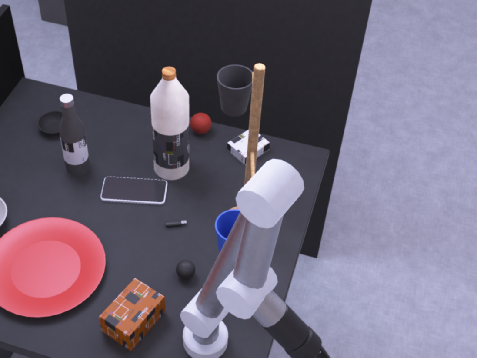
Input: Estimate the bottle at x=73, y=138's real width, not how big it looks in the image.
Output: Around 6 cm.
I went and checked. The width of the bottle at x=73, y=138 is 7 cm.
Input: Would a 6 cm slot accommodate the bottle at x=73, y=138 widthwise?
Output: No.
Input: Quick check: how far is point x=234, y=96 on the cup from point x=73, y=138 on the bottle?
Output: Around 49 cm.
